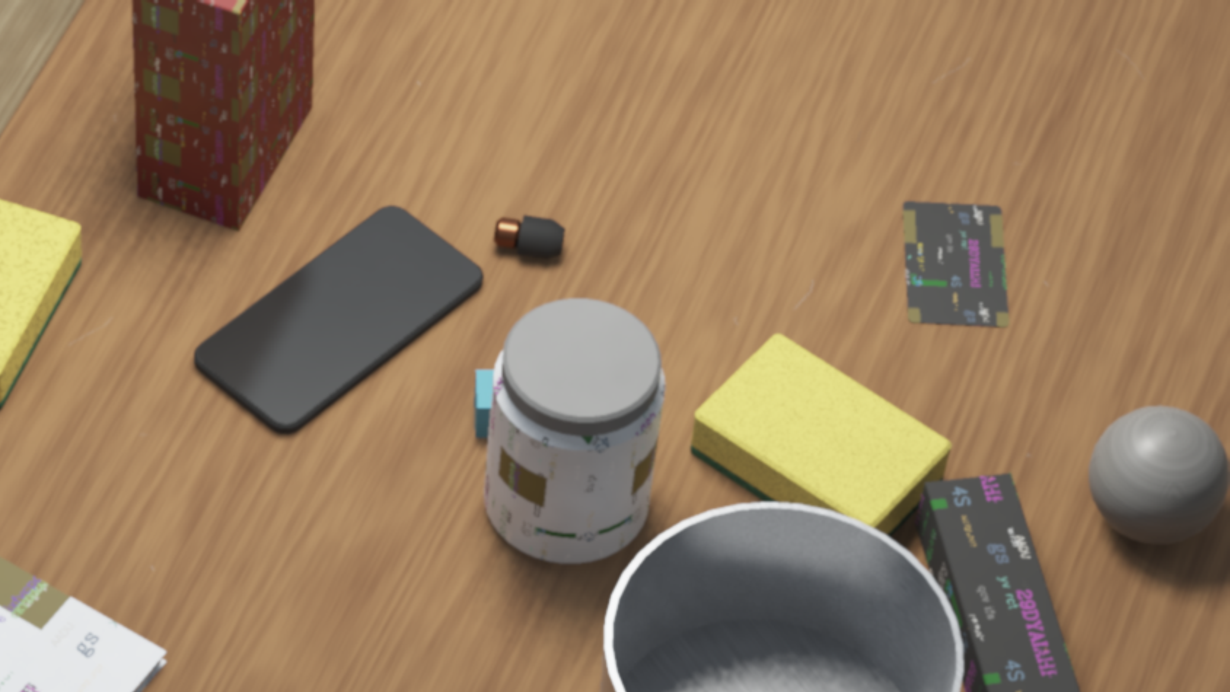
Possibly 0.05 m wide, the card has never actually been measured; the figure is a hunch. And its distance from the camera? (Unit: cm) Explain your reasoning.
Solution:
Actual size ≈ 5.4 cm
Edges: (905, 266), (1004, 262)
Size in the image = √((1004 - 905)² + (266 - 262)²) = 99 px
Focal length ≈ 3970 px
Depth = focal length · actual size / size in the image = 3970 · 5.4 / 99 = 216.5 cm
